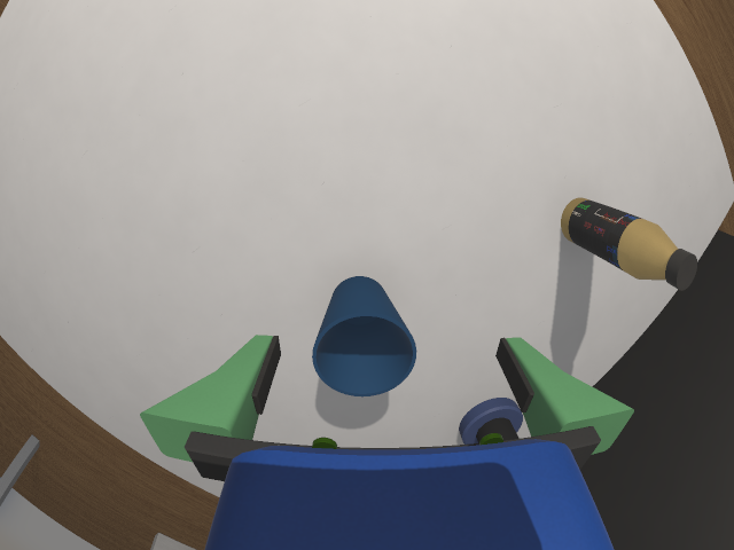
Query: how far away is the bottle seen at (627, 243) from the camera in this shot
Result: 221 millimeters.
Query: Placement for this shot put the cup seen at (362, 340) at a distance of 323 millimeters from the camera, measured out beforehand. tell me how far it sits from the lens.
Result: 323 millimeters.
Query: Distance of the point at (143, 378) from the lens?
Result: 364 millimeters.
